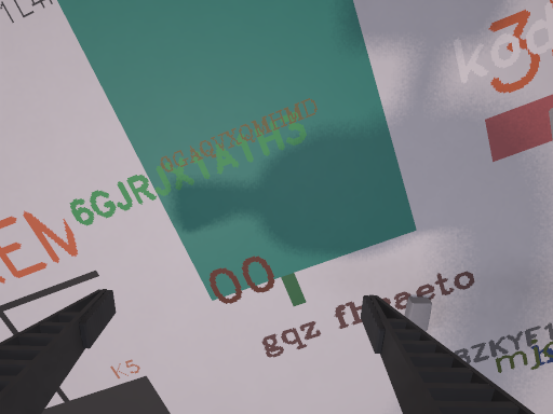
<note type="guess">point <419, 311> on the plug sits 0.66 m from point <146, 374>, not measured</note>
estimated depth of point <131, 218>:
0.168 m
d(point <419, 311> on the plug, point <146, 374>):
0.162 m
